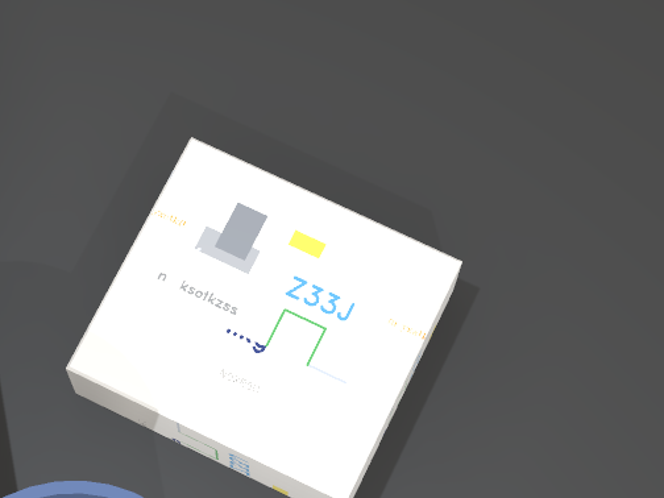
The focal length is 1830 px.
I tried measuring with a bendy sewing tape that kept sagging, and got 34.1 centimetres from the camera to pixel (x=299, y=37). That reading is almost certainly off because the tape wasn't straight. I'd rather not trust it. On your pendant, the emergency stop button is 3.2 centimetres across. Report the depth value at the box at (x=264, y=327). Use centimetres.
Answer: 50.3 centimetres
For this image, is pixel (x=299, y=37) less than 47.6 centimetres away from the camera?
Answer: No
